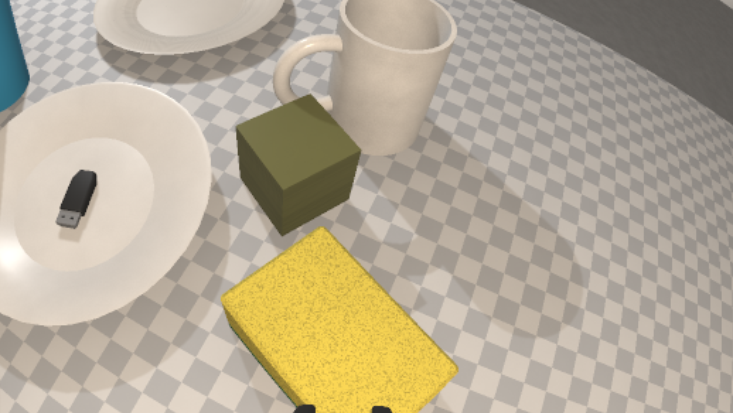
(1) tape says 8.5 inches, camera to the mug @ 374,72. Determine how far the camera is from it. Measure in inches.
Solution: 8.5
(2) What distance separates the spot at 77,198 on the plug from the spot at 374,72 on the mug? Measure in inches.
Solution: 6.5
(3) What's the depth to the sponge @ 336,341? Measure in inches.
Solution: 6.7
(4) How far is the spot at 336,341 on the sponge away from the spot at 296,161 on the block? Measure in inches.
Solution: 3.2
